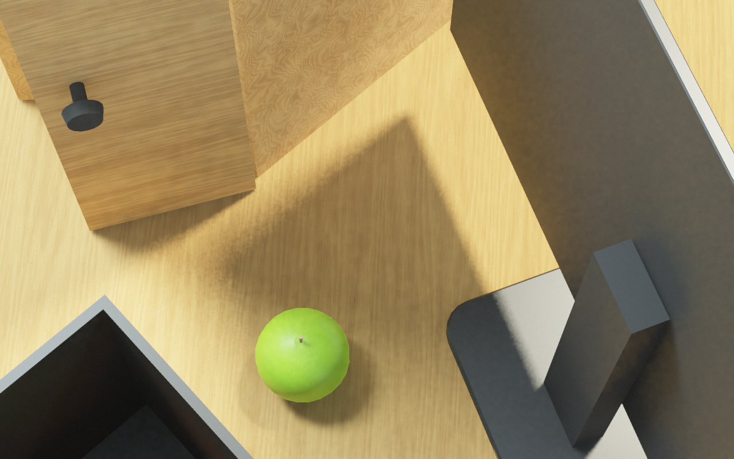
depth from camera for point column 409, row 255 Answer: 123.1cm
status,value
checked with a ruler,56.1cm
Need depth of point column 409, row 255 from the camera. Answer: 56.1cm
